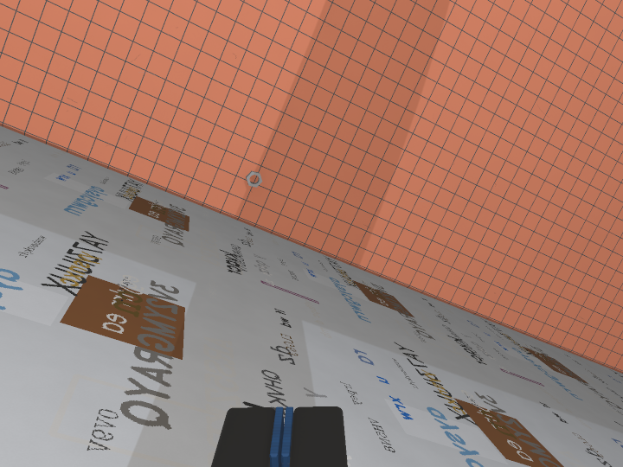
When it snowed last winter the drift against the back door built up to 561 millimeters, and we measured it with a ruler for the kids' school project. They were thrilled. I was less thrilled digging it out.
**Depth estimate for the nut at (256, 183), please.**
The range from the camera to the nut at (256, 183) is 357 millimeters.

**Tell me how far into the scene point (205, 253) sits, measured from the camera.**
In camera coordinates, point (205, 253) has a depth of 620 millimeters.

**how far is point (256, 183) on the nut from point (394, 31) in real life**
Going straight from point (256, 183) on the nut to point (394, 31) covers 138 millimeters.

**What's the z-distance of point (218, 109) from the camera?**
The distance from the camera to point (218, 109) is 344 millimeters.

